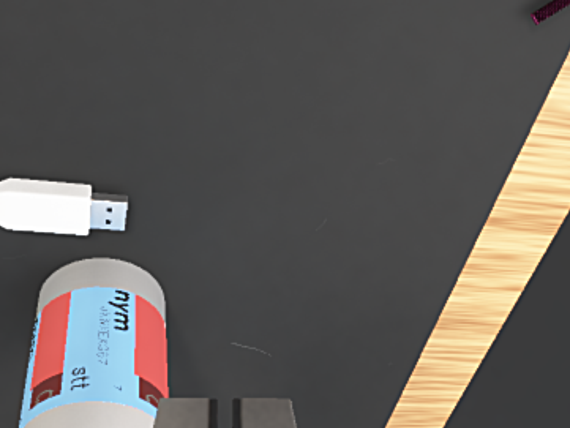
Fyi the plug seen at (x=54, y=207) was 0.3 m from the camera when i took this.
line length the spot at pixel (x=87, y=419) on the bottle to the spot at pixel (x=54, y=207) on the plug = 0.09 m
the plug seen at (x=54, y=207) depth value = 0.3 m
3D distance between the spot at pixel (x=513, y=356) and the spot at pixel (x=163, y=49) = 1.695 m
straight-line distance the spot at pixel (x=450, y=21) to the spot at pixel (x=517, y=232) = 0.125 m
